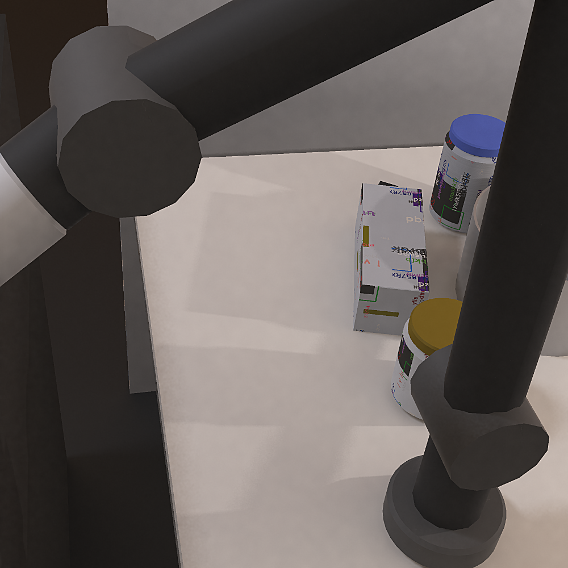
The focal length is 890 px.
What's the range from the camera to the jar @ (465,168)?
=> Measured from the camera, the jar @ (465,168) is 1113 mm away.
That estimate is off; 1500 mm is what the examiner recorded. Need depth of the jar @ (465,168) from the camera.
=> The jar @ (465,168) has a depth from the camera of 1500 mm.
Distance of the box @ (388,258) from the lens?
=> Seen from the camera, the box @ (388,258) lies at a depth of 1369 mm.
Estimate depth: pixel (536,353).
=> Pixel (536,353) sits 881 mm from the camera.
